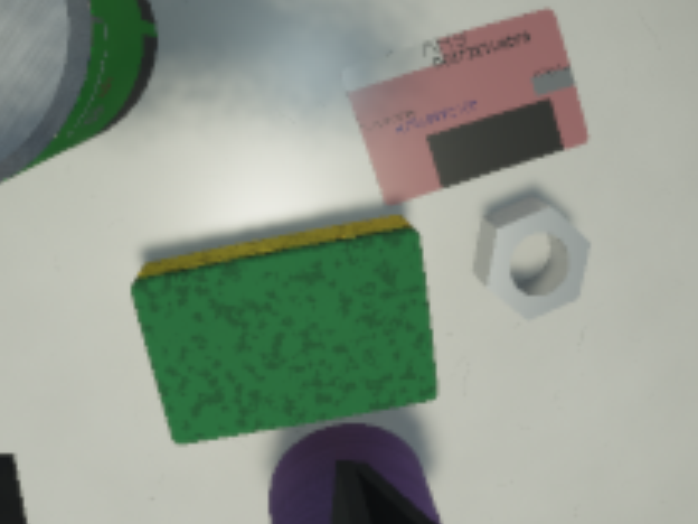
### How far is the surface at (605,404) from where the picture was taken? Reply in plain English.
Along the camera's viewing axis, the surface at (605,404) is 30.4 centimetres out.

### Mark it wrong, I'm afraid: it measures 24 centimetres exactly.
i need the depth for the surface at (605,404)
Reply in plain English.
The depth of the surface at (605,404) is 24 centimetres.

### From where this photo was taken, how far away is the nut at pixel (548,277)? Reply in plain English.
In camera coordinates, the nut at pixel (548,277) has a depth of 21.6 centimetres.

